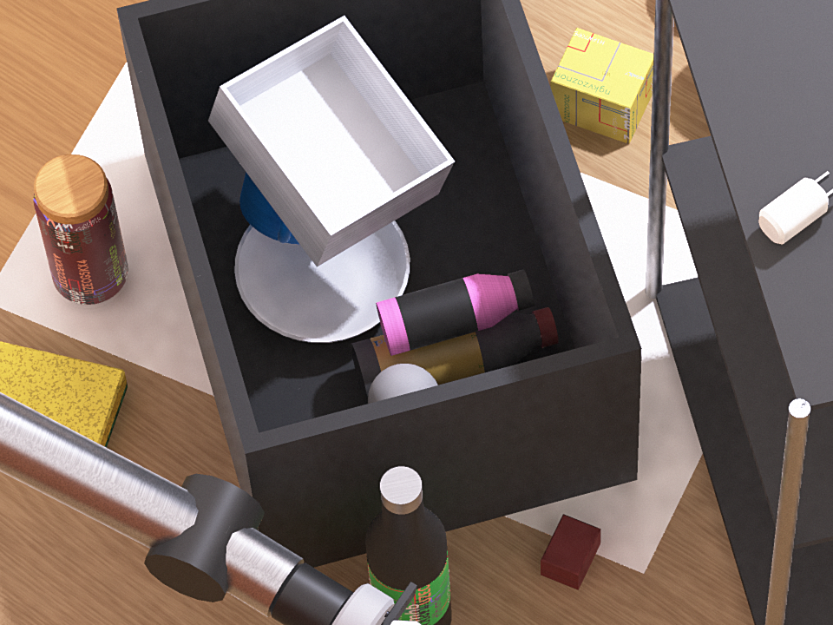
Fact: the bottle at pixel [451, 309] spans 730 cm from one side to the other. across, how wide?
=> Roughly 4 cm. The 730 cm figure must have the wrong number or unit.
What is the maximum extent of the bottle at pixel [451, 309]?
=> 12 cm
